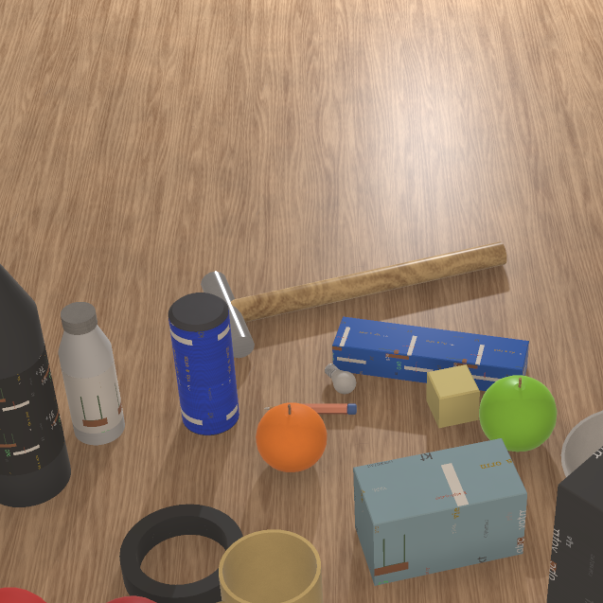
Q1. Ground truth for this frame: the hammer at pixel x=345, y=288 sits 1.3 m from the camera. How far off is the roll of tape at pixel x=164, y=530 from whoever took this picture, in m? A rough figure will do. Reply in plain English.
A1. The distance between the lens and the roll of tape at pixel x=164, y=530 is 1.1 m.

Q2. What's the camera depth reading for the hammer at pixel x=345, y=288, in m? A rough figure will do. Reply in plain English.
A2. Seen from the camera, the hammer at pixel x=345, y=288 lies at a depth of 1.3 m.

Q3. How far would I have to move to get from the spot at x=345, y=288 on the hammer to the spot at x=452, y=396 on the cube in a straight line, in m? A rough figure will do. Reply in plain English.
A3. In the real scene, the spot at x=345, y=288 on the hammer and the spot at x=452, y=396 on the cube are separated by 0.2 m, point to point.

